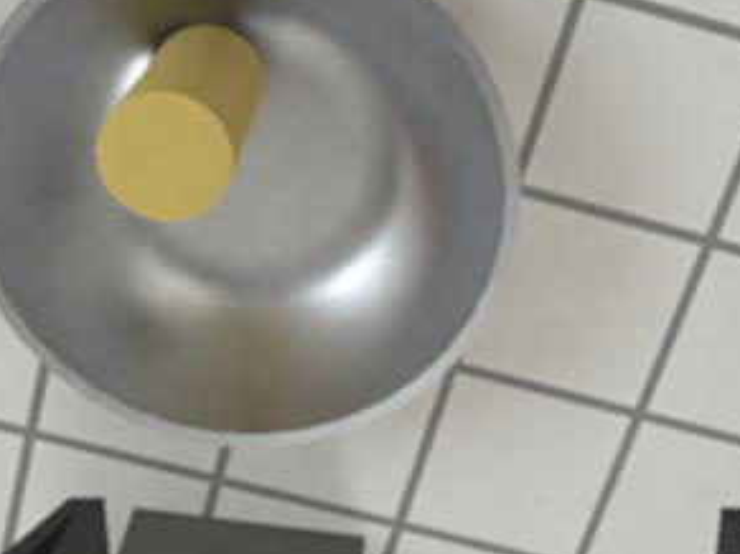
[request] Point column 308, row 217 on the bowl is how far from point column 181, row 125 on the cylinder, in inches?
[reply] 2.6 inches
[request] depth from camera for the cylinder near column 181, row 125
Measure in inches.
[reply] 8.5 inches
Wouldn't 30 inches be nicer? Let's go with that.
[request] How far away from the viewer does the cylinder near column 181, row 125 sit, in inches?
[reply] 8.5 inches
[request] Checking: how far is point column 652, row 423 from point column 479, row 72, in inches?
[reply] 4.3 inches
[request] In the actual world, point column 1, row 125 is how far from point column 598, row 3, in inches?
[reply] 4.9 inches
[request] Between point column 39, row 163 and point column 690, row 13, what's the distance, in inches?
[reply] 5.5 inches
